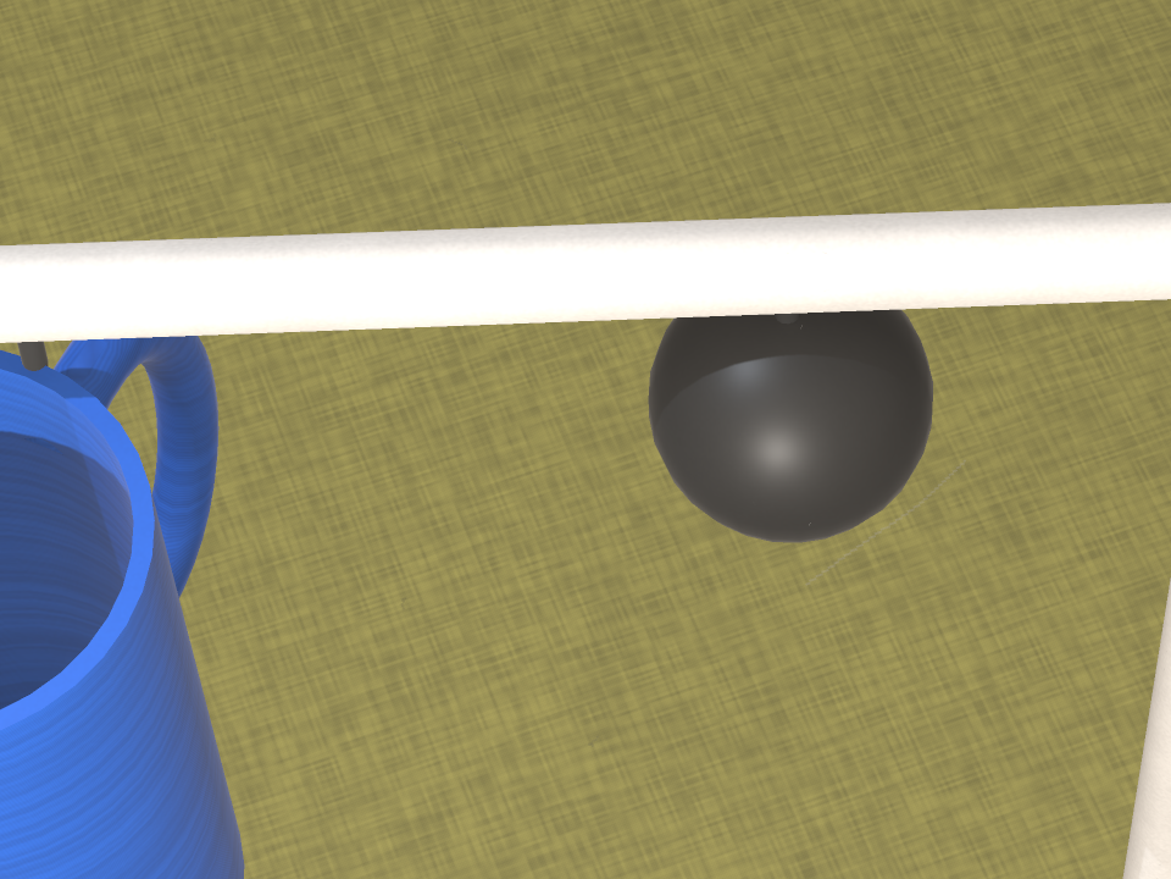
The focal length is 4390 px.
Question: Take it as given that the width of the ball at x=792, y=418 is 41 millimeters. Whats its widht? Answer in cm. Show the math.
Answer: Real size = 4.1 cm, as given
No estimate is needed, so the answer is 4.1 cm.
